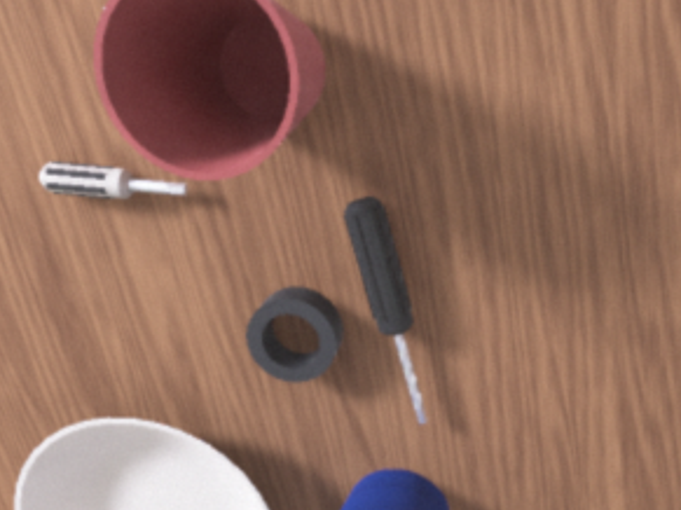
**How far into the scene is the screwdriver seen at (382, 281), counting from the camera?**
It's about 33.4 cm away.

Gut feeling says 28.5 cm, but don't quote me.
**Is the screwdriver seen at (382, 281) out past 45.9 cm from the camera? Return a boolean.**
false

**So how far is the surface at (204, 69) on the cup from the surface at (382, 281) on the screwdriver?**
Roughly 13.2 cm in a straight line.

